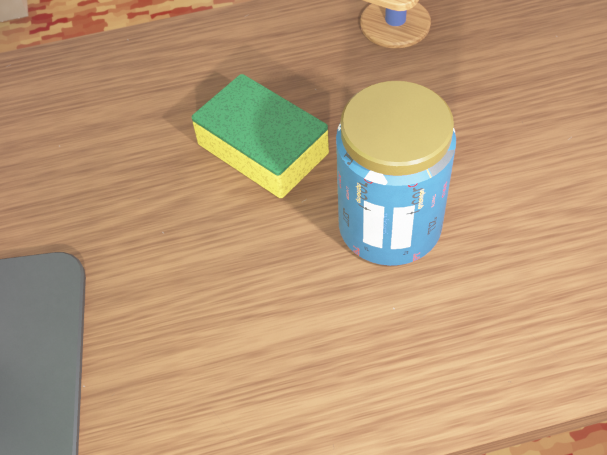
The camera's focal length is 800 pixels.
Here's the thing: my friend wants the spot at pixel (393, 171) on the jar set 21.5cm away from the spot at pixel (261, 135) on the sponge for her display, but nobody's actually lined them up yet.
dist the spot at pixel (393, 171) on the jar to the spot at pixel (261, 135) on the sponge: 17.8cm
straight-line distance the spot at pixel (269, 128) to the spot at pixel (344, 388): 23.9cm
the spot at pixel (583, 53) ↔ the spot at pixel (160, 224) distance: 44.6cm
